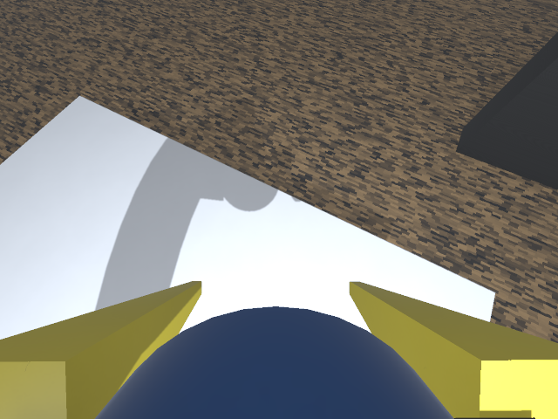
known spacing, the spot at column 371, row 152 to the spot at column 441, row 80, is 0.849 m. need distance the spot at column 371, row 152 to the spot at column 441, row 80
0.849 m
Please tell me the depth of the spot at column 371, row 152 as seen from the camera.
1.482 m
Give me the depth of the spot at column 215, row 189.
0.474 m
